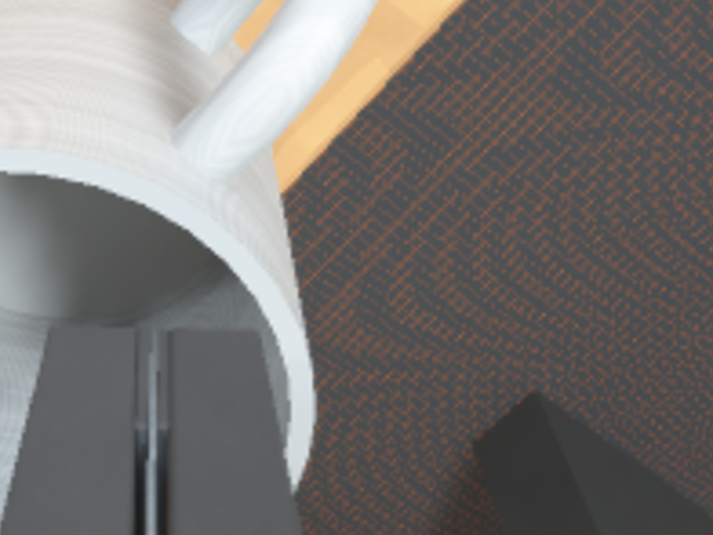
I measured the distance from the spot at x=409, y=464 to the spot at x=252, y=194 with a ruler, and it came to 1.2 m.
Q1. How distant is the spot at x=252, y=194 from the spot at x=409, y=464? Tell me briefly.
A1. According to the information above, 1.2 m.

